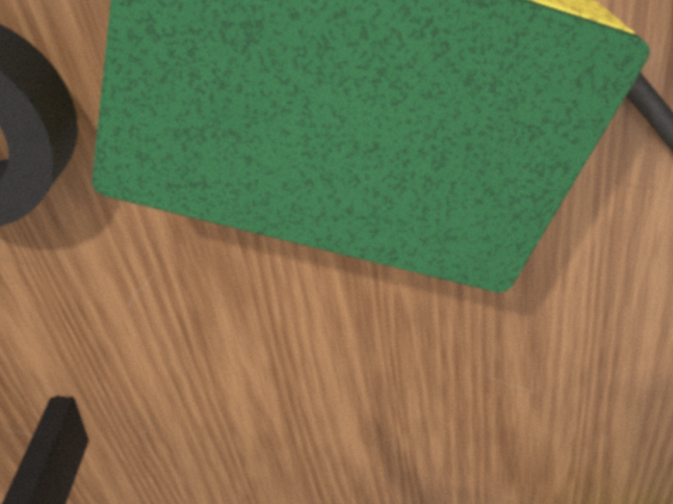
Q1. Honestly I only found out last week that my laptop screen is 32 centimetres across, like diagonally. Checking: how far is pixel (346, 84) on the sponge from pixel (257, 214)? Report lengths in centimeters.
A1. Roughly 4 centimetres.

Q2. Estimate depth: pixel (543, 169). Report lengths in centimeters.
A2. Roughly 15 centimetres.

